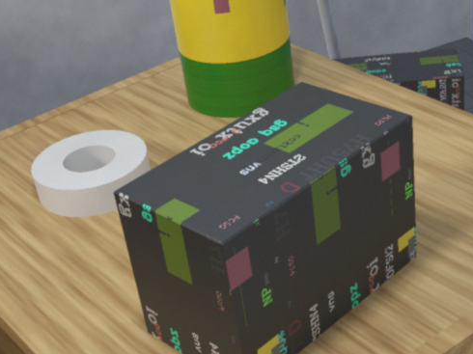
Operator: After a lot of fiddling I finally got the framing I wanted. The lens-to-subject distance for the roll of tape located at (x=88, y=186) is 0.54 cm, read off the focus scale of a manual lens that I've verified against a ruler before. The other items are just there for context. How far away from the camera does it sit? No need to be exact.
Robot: About 0.54 metres, going by the photo. Is 0.54 cm a typo?
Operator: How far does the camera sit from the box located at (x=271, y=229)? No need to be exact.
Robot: About 0.39 metres.
